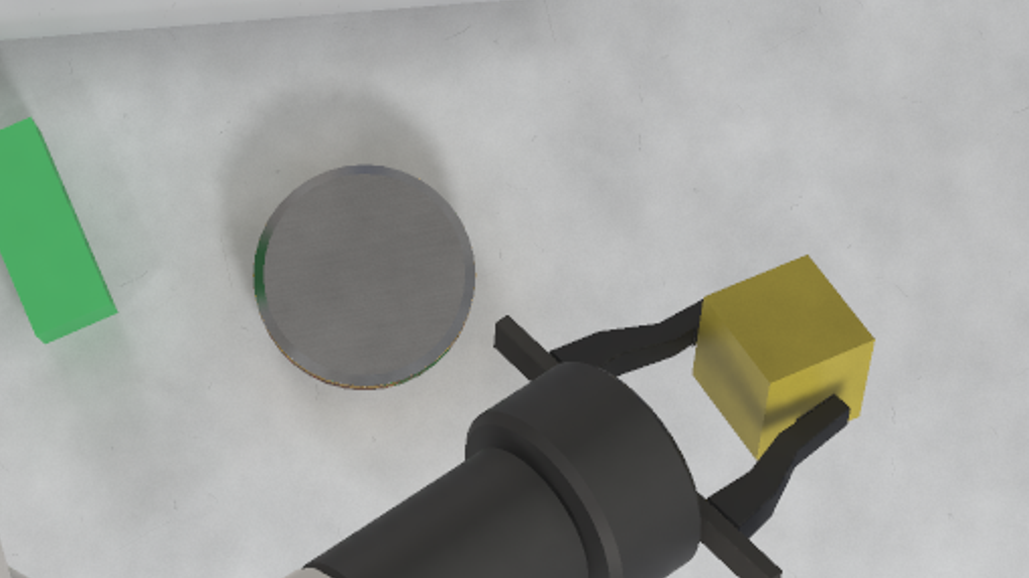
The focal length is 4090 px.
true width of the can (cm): 8
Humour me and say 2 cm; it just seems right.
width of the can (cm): 8
